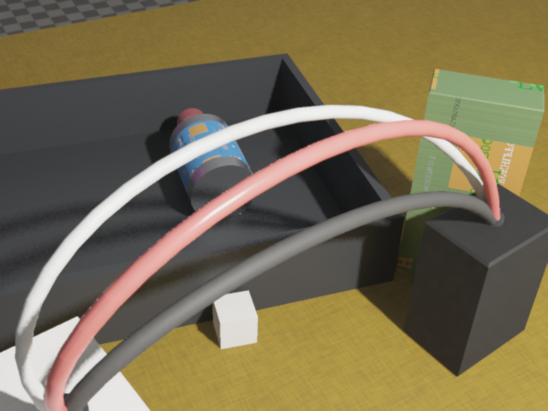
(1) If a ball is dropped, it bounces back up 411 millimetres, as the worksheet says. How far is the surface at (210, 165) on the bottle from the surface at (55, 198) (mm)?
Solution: Approx. 170 millimetres.
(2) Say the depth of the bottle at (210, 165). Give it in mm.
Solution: Approx. 716 millimetres.
